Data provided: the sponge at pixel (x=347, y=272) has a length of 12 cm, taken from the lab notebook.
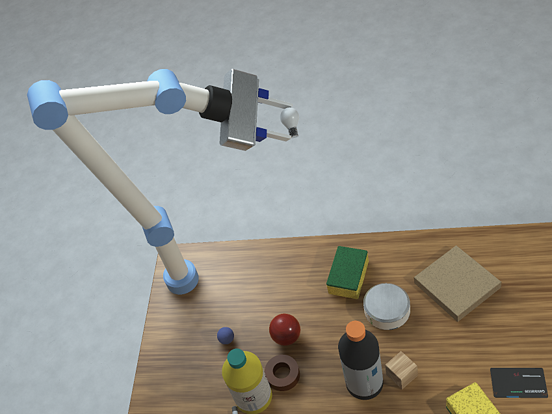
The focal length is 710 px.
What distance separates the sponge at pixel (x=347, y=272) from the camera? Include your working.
True span ≈ 12.0 cm (from the question)
Edges: (341, 295), (354, 248)
Span in pixels = √((354 − 341)² + (295 − 248)²) = 49 px
Distance = focal length × true span / span in pixels = 710 × 12.0 / 49 = 173.9 cm
